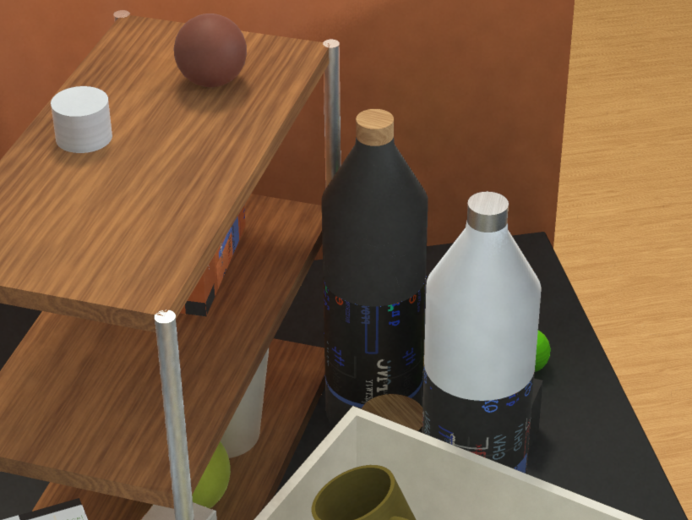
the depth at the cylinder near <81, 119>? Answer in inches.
About 47.4 inches from the camera.
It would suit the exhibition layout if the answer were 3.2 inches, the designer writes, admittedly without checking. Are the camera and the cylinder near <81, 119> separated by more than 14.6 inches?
yes
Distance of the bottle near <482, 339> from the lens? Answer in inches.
Roughly 48.9 inches.
